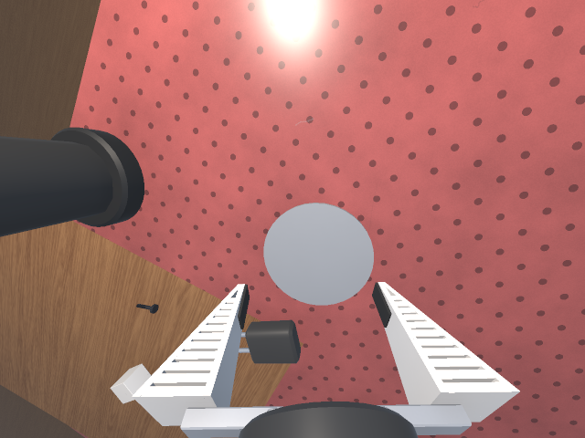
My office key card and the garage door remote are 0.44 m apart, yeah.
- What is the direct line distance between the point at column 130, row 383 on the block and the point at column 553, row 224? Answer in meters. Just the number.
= 0.431
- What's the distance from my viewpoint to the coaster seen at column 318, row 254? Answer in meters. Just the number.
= 0.184
